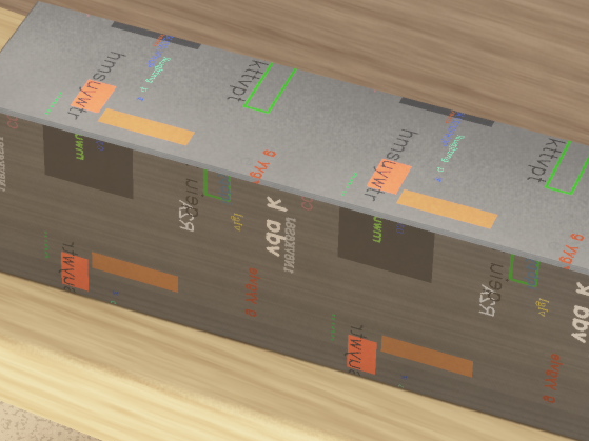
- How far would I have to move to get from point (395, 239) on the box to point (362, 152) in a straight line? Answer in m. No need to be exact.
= 0.02
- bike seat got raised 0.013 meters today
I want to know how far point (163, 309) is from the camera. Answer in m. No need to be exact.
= 0.7
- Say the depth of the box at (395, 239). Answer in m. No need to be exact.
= 0.66
